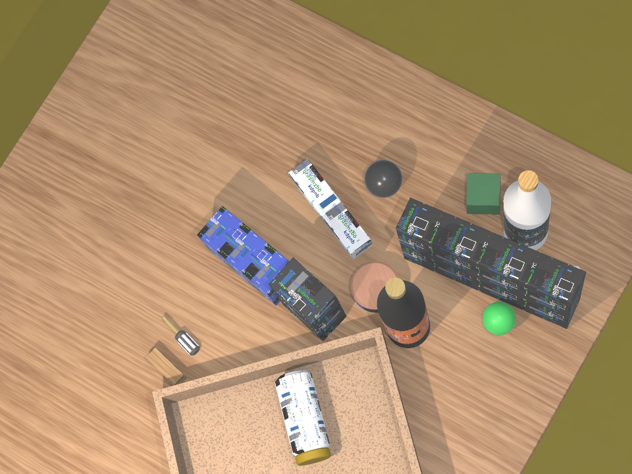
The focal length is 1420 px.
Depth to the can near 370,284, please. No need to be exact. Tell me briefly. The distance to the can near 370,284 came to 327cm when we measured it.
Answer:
It's 327cm away.
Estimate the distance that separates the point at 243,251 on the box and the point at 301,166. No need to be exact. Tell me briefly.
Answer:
Straight line: 27cm.
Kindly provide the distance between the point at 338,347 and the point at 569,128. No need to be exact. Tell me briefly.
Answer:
I get 165cm.
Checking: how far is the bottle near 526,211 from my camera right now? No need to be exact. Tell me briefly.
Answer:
The camera is 302cm from the bottle near 526,211.
